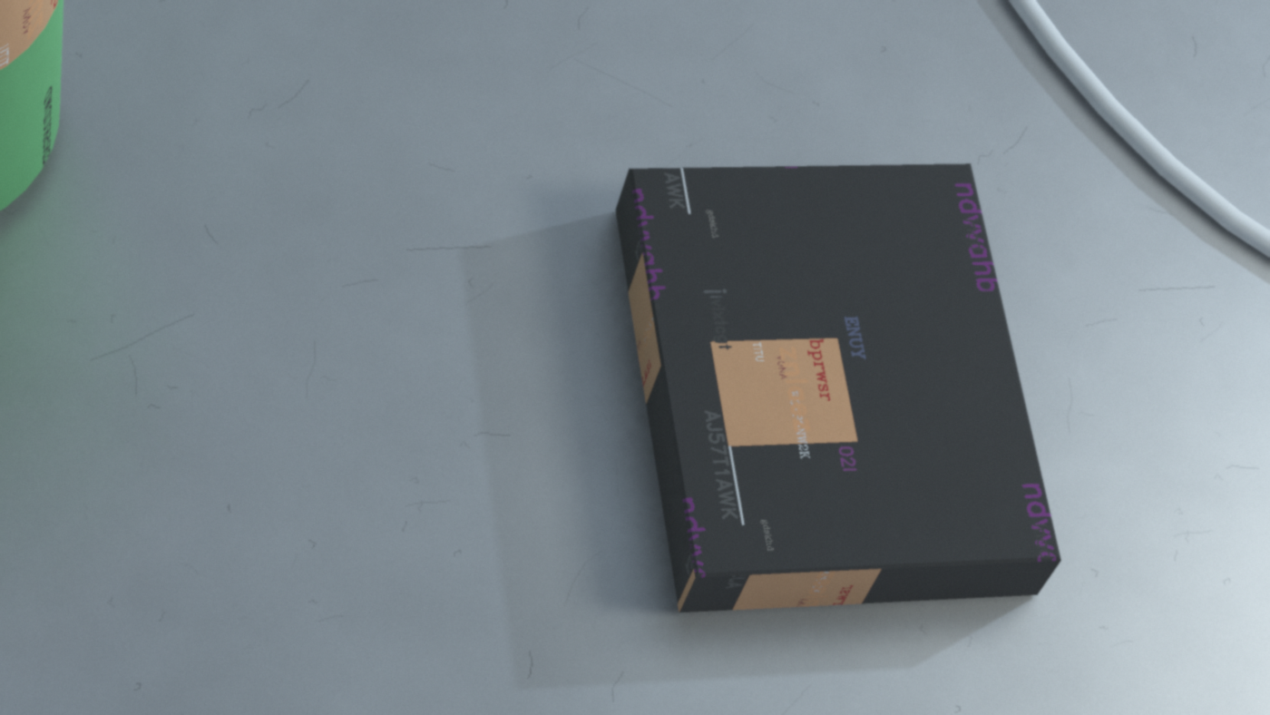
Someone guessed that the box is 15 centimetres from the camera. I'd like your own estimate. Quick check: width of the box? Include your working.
Distance ≈ 76.7 cm
Opposite edges: (647, 411), (1013, 353)
Size in the image = √((1013 − 647)² + (411 − 353)²) = 371 px
Focal length ≈ 2970 px
True size = distance × size in the image / focal length = 76.7 × 371 / 2970 = 9.6 cm
